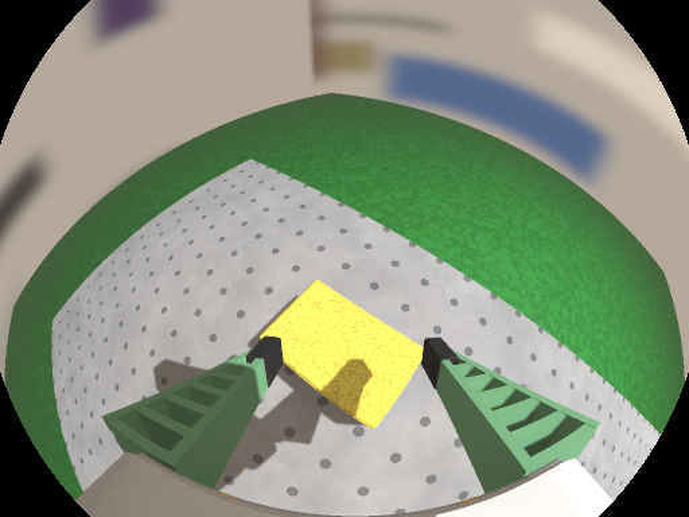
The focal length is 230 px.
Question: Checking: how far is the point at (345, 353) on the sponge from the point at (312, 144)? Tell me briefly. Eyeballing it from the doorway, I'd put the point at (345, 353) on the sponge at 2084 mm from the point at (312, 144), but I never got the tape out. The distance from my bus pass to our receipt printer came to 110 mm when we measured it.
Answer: roughly 2586 mm

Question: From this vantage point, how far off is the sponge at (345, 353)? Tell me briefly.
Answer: 147 mm, roughly.

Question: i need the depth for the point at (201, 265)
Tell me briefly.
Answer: I'd estimate 243 mm.

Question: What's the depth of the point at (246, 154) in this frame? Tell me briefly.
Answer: 2266 mm from the camera.

